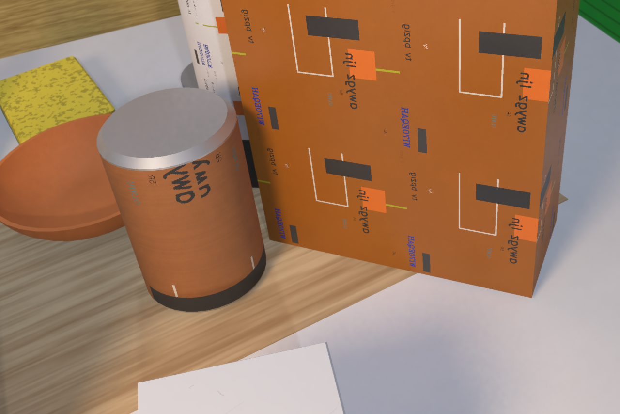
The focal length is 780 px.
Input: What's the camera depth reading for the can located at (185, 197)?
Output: 15.4 inches
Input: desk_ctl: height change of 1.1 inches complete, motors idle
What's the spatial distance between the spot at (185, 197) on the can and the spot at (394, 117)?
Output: 4.4 inches
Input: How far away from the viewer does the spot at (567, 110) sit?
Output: 16.5 inches
